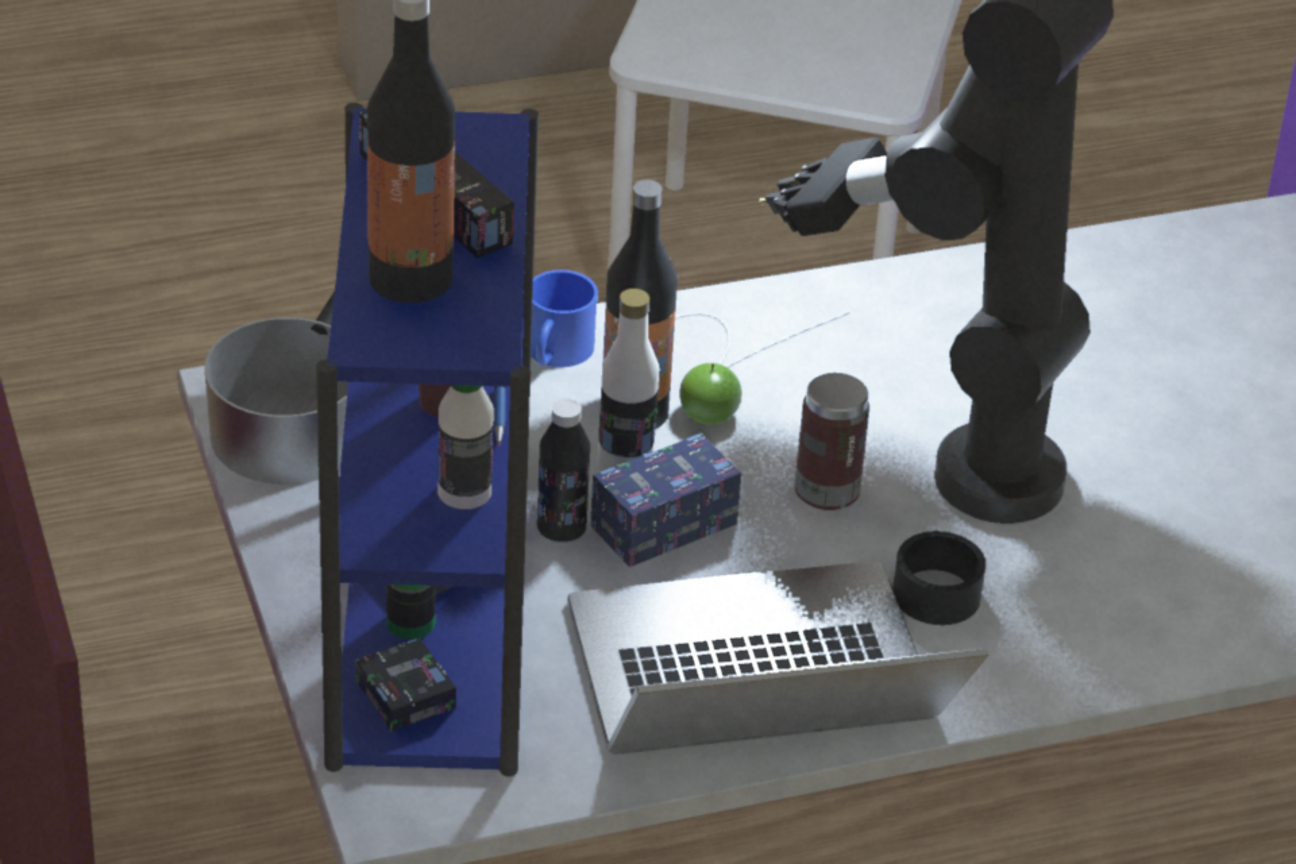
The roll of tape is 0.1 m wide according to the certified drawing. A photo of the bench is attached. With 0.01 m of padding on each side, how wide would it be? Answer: It works out to 0.12 m.
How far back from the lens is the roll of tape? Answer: It's 3.75 m away.
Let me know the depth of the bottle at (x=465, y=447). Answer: 3.41 m.
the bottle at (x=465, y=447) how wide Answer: 0.05 m
